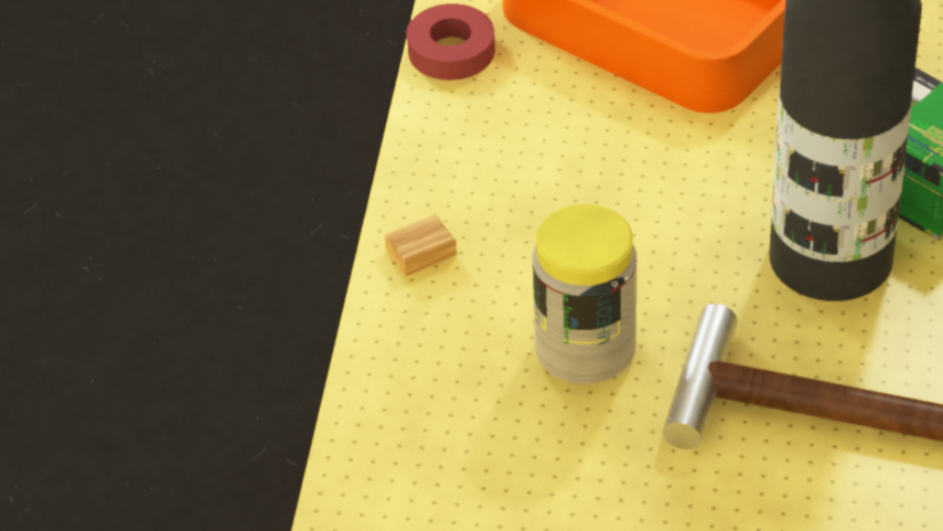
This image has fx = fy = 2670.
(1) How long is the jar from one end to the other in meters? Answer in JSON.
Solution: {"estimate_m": 0.12}
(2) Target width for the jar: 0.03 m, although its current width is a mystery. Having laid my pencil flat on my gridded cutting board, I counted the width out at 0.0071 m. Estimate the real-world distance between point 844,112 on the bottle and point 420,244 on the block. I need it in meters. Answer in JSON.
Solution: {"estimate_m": 0.33}
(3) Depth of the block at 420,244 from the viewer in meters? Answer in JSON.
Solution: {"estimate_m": 1.89}
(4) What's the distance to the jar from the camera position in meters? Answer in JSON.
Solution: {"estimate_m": 1.75}
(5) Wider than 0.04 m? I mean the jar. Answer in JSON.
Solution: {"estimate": true}
